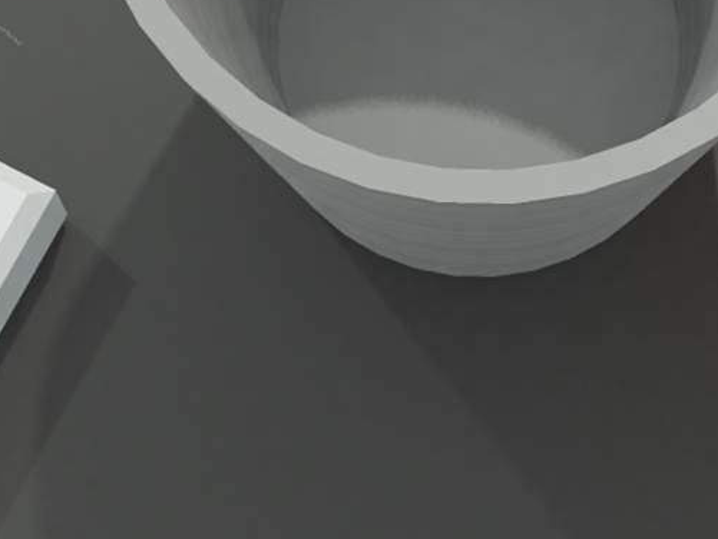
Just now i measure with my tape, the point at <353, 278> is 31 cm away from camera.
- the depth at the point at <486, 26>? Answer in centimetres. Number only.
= 31.1
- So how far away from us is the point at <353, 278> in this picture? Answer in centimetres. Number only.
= 31
